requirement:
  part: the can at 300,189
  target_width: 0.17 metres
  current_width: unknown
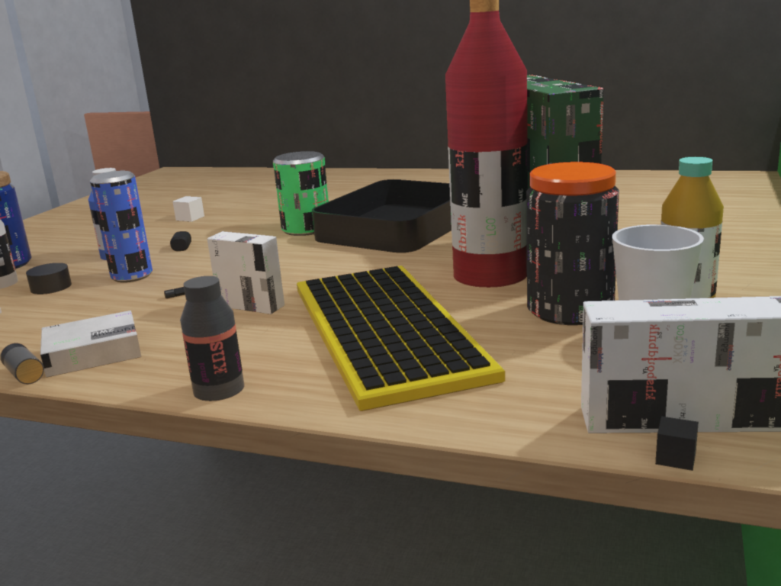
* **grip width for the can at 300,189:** 0.07 metres
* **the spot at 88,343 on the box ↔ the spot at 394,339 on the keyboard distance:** 0.29 metres
